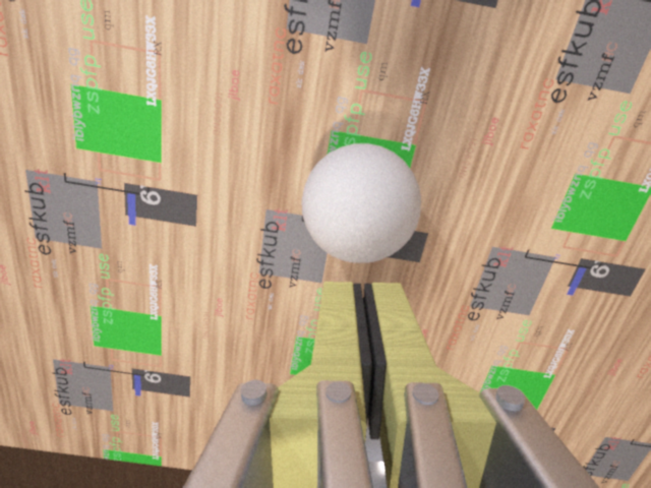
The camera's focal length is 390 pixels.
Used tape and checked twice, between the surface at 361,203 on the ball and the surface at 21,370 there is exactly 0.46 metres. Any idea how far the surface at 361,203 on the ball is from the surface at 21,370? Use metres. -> 0.46 metres.
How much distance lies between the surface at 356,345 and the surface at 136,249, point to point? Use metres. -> 0.34 metres.
